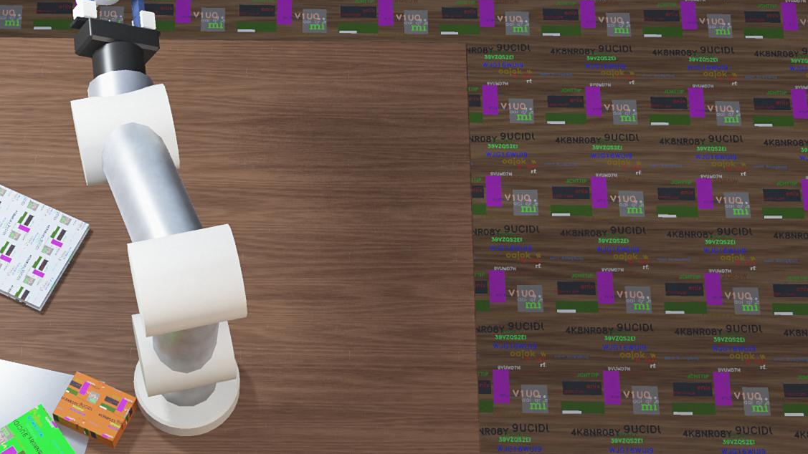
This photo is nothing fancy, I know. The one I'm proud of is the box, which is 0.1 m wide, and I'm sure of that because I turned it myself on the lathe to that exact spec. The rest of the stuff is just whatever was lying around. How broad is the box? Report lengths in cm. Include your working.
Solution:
Physical size ≈ 10.0 cm (your figure)
So the width is 10.0 cm.
